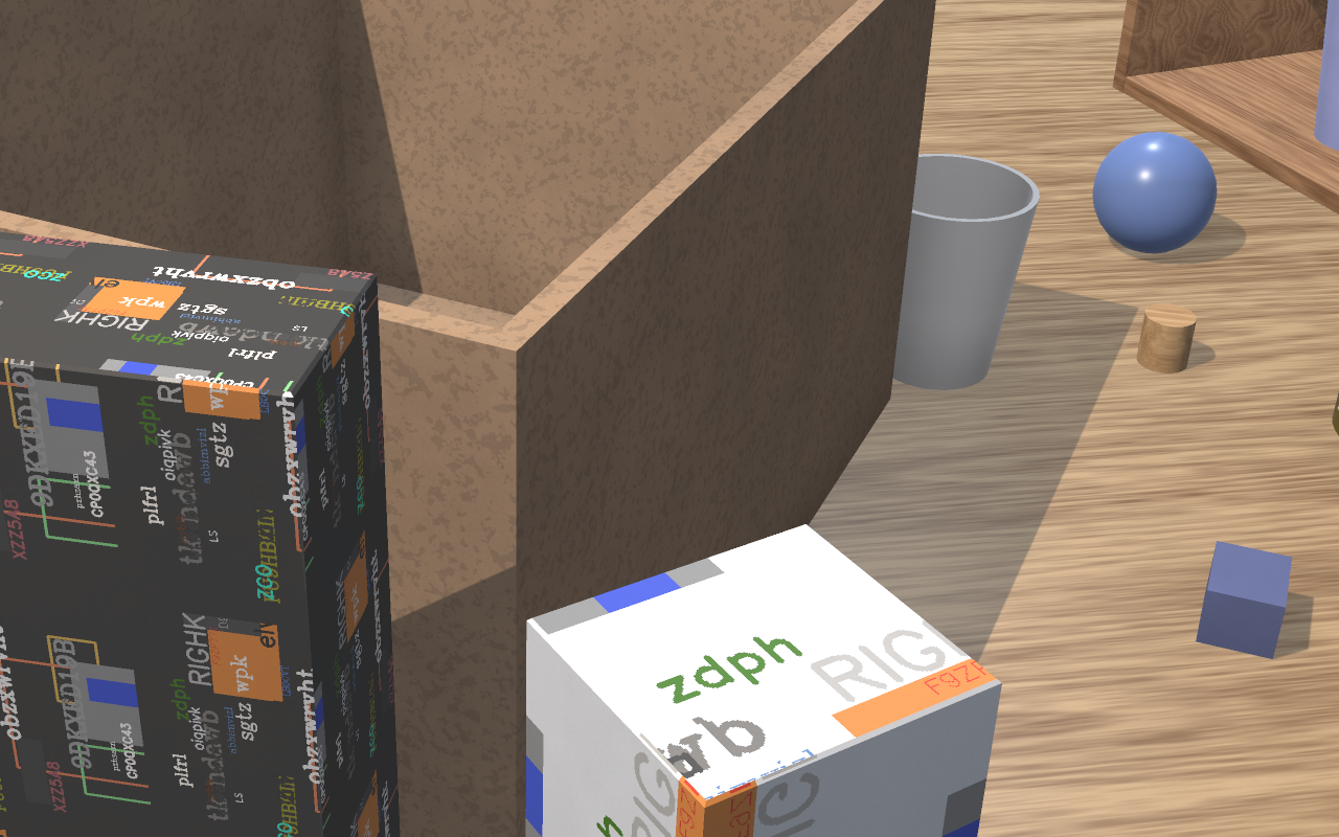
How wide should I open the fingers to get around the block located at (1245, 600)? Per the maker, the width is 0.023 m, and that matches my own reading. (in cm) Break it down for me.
Actual size = 2.3 cm (given)
Answer: 2.3 cm
